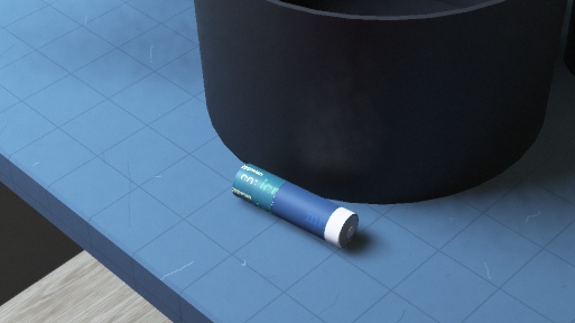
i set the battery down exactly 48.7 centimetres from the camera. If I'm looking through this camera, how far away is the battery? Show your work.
Distance from the camera ≈ 48.7 cm (your figure)
Answer: 48.7 cm
